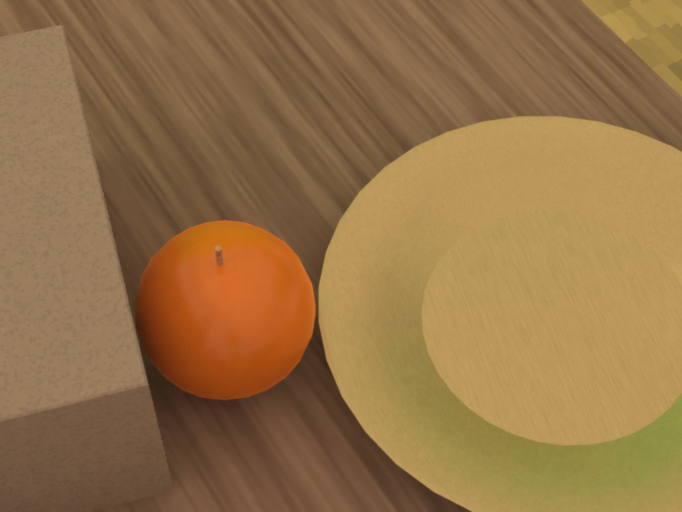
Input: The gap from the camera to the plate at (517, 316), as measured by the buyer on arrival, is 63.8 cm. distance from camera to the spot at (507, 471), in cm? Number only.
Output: 58
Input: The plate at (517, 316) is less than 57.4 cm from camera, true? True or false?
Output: false
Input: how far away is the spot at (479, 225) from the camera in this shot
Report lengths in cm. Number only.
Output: 67
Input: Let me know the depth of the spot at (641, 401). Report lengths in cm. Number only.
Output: 61.1
